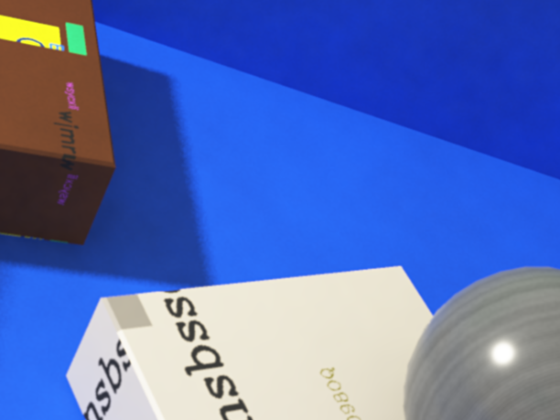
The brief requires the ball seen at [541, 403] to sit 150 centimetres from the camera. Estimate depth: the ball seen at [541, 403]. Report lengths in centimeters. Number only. 24.9
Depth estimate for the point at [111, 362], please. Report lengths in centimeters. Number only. 28.8
